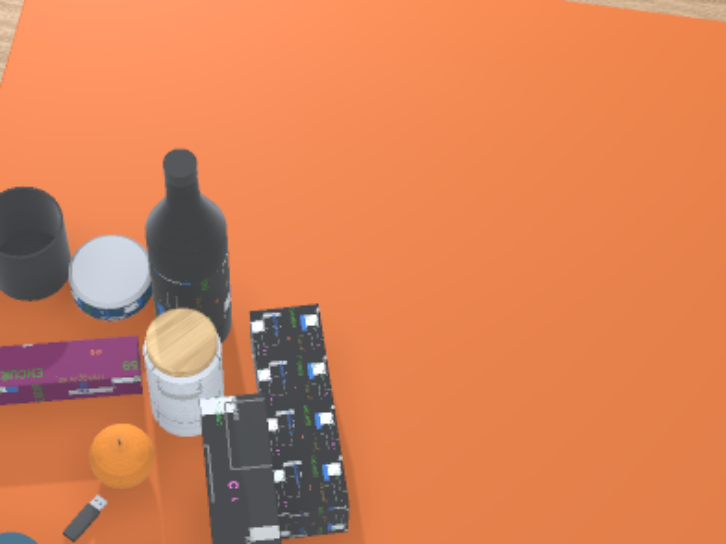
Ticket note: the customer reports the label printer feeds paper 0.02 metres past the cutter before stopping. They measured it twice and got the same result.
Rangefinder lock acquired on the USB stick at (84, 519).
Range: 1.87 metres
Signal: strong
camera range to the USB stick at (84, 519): 1.87 metres.
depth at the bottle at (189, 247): 1.79 metres.
